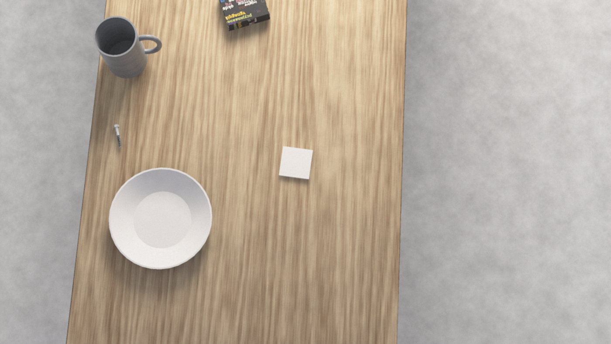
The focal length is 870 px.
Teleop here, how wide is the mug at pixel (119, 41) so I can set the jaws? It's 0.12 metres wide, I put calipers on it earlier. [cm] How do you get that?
True size ≈ 12.0 cm, as given
So the width is 12.0 cm.
